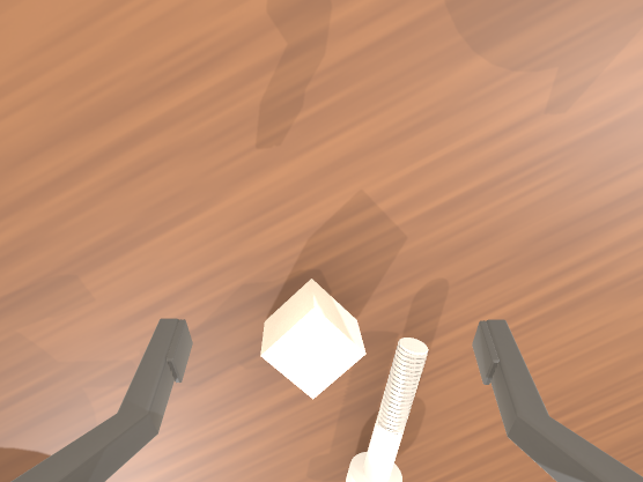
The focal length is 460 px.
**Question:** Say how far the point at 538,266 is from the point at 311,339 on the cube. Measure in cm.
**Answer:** Approximately 9.5 centimetres

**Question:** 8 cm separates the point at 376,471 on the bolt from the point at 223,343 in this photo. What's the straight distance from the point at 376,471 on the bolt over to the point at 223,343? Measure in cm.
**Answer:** 8 centimetres

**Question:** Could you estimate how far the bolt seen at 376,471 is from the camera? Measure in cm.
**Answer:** Approximately 18.5 centimetres

